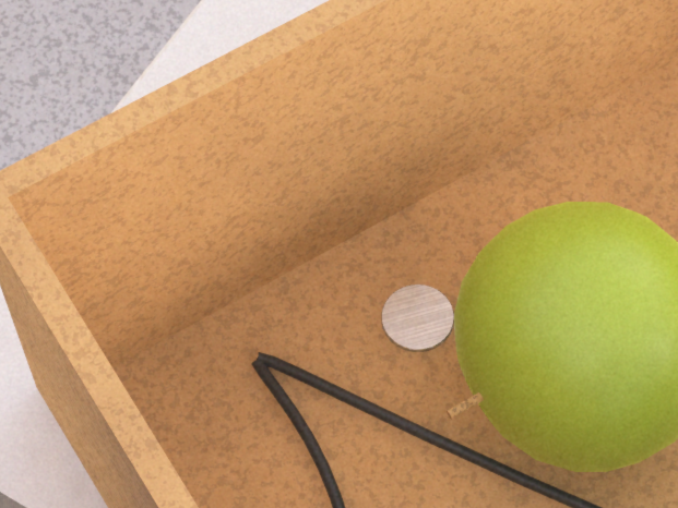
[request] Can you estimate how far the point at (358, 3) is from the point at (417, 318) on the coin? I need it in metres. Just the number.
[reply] 0.121
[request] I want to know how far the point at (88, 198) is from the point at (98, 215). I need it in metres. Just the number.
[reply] 0.01
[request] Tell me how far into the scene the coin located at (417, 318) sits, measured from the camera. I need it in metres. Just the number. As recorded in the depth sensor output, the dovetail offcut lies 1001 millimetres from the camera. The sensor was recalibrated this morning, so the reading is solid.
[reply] 0.658
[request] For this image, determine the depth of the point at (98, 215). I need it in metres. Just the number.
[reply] 0.579
